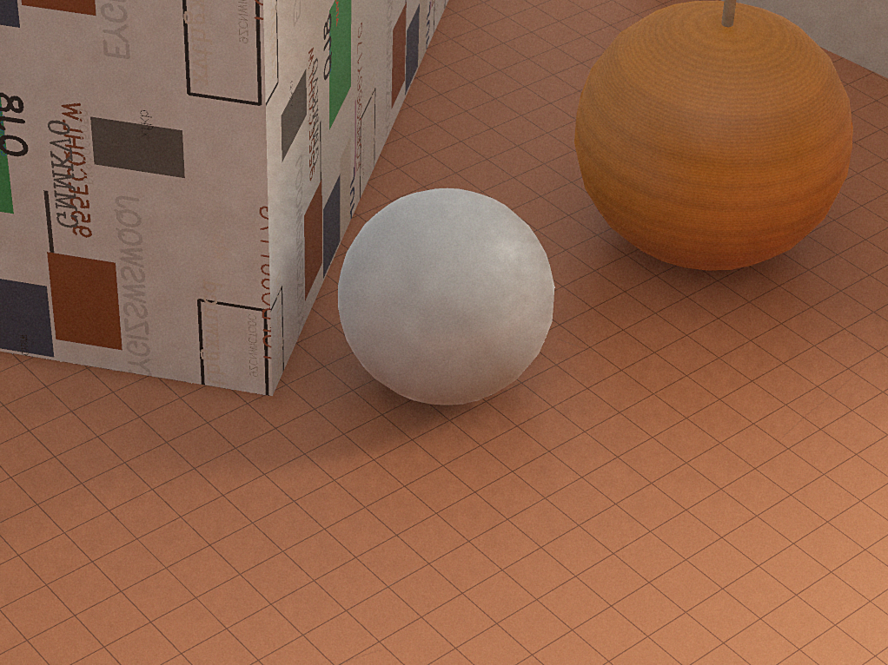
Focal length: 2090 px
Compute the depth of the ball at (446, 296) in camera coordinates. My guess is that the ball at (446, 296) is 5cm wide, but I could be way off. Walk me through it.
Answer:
Physical size ≈ 4.2 cm
Edge pixels: (338, 296), (553, 296)
Apparent size = 553 - 338 = 215 px
Depth = focal length * physical size / apparent size = 2090 * 4.2 / 215 = 40.8 cm
